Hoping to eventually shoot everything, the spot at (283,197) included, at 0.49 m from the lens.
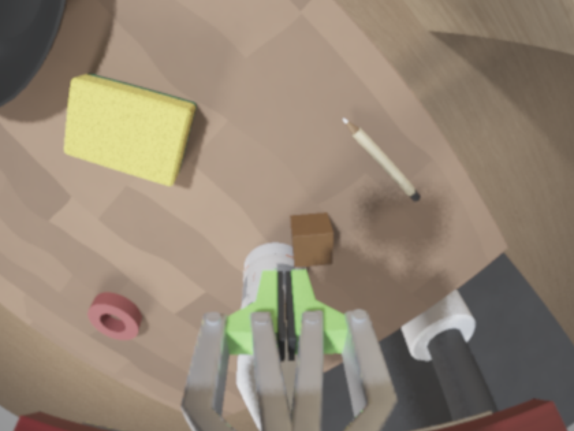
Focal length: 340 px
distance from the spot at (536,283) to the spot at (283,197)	2.049 m.
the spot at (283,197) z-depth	0.276 m.
